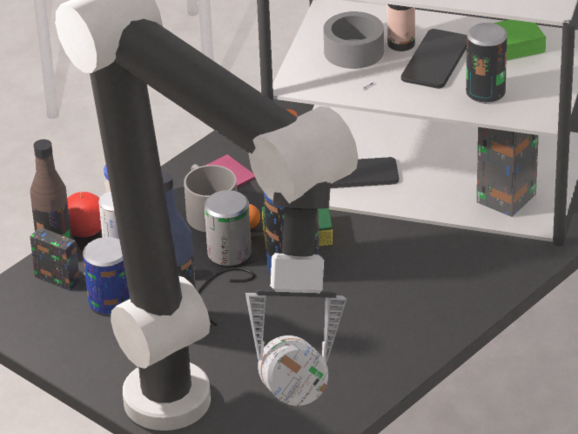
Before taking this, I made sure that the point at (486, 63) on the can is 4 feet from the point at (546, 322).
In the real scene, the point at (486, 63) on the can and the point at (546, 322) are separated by 4 feet, point to point.
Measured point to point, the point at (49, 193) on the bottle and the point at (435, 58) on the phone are 2 feet apart.
